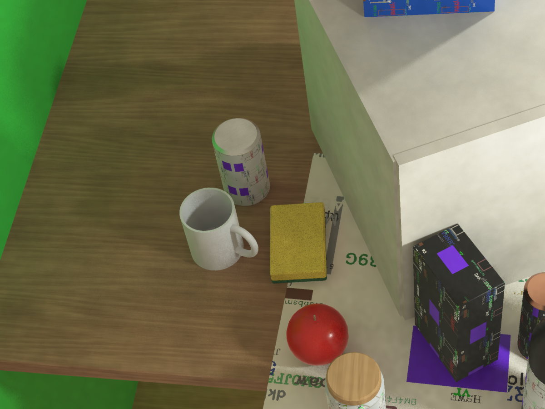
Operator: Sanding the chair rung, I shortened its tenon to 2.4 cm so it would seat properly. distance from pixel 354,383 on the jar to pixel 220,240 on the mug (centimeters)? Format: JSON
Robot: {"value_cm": 30}
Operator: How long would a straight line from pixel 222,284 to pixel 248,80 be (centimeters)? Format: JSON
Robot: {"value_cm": 37}
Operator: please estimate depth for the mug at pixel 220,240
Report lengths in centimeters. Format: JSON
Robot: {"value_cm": 152}
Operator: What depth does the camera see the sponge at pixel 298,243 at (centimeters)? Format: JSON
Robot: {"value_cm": 155}
